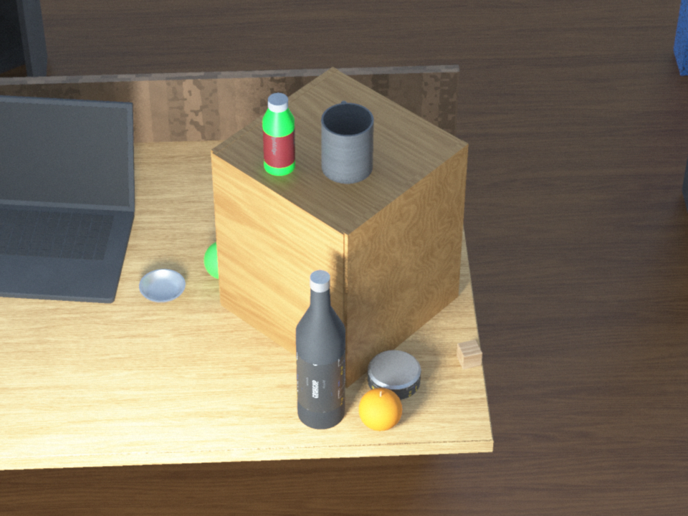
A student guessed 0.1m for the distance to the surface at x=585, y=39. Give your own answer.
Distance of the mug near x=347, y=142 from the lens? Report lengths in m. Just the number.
2.8
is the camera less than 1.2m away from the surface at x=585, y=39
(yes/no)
no
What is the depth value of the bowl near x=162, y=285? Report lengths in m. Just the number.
3.2
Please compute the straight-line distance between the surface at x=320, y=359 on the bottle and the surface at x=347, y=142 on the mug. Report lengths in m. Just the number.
0.3
